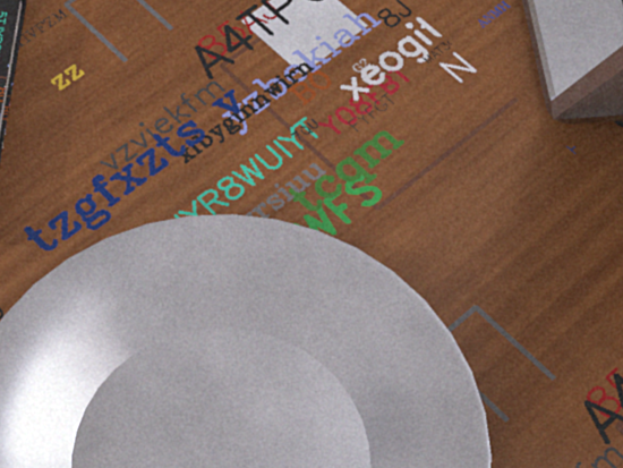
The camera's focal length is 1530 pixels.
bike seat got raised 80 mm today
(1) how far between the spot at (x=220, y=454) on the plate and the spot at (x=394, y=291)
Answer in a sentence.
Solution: I'd say 92 mm.
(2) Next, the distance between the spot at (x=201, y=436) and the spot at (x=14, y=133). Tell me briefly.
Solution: approx 162 mm
